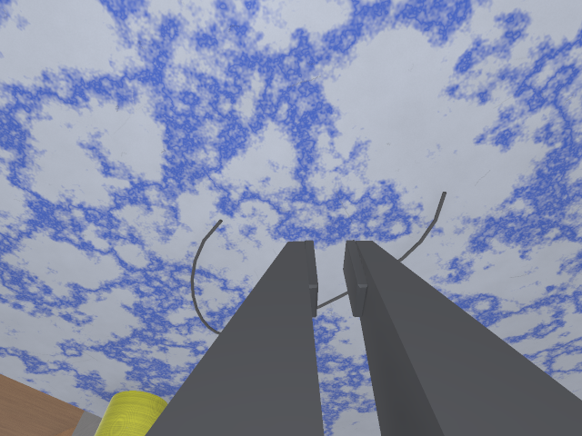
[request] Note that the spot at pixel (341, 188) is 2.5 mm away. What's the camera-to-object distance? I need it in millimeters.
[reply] That 2.5 mm doesn't fit this picture. I'd estimate 242 mm.
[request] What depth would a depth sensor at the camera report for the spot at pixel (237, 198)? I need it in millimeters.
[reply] 248 mm
